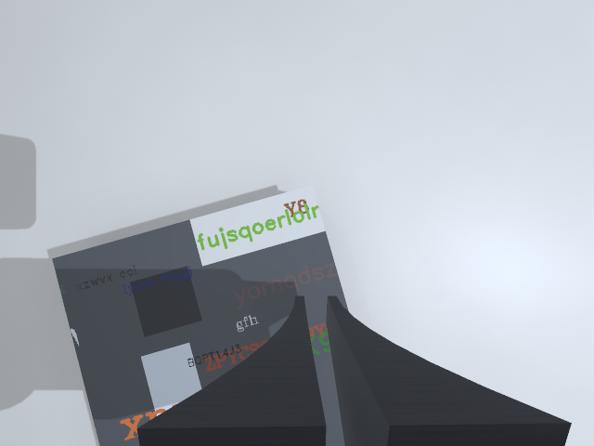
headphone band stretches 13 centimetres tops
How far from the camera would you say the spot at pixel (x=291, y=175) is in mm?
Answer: about 152 mm
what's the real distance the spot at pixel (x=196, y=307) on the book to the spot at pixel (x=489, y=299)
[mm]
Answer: about 156 mm
